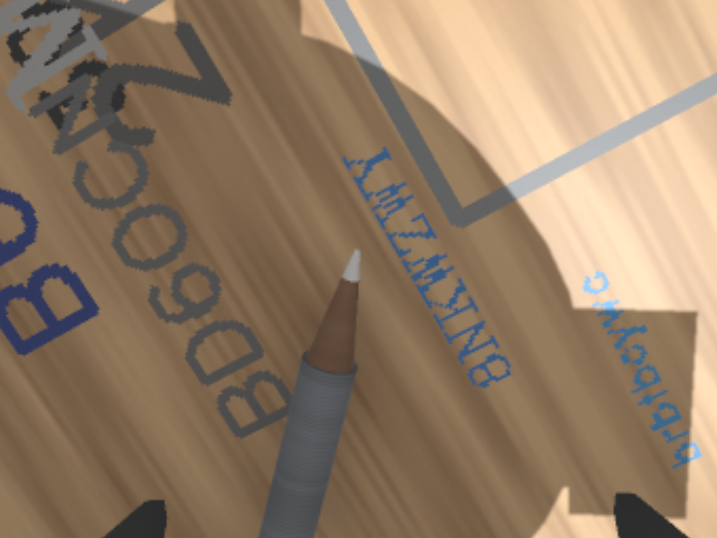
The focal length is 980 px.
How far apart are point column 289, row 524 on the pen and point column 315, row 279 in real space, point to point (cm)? roughly 3.7cm
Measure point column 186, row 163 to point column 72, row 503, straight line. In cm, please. Around 6.1cm.
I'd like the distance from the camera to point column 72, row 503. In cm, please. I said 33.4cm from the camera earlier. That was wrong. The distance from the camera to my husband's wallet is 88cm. Maybe 16.2cm.
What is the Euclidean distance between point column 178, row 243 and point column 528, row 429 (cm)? They're about 6cm apart.
